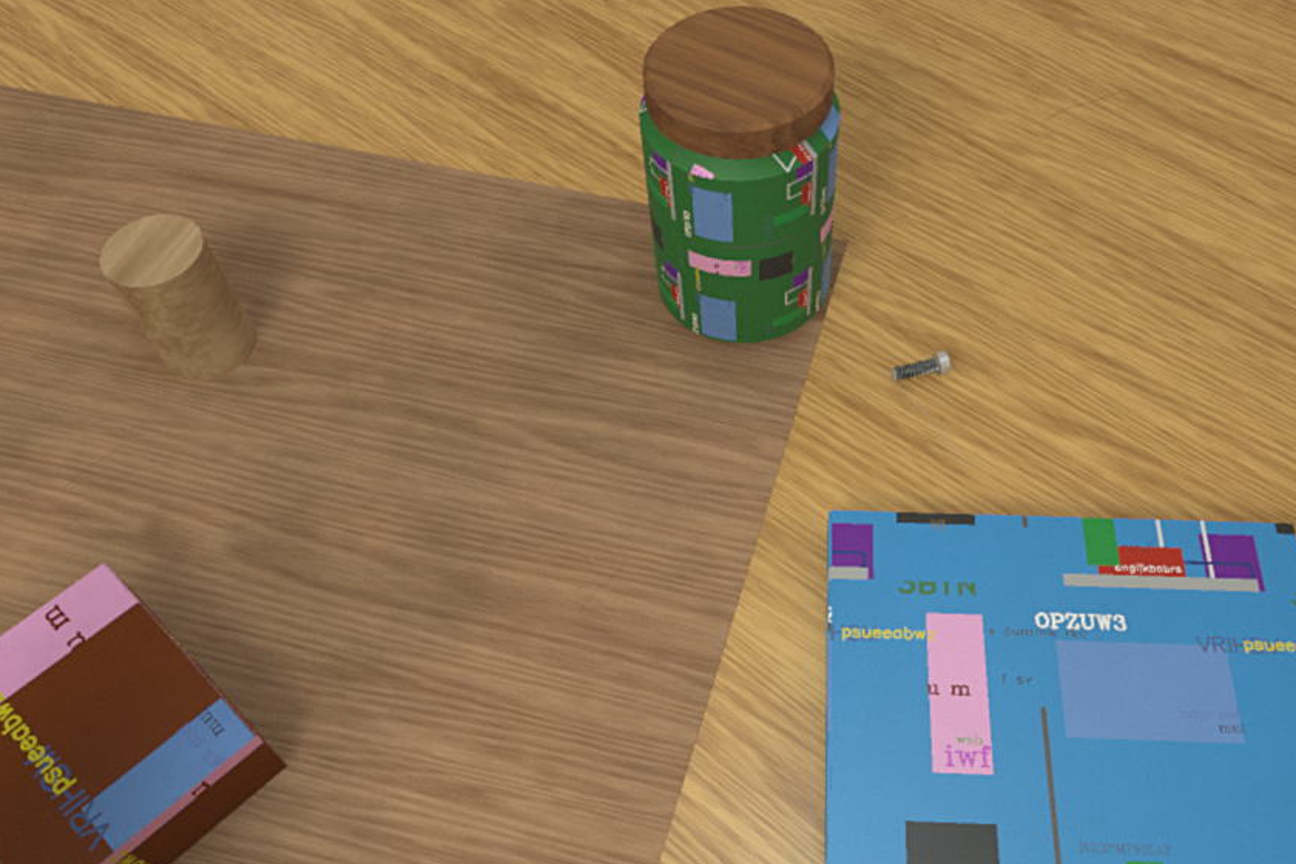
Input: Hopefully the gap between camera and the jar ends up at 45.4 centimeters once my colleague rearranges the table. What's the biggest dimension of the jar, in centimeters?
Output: 12.1 centimeters
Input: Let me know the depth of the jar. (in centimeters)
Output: 39 centimeters
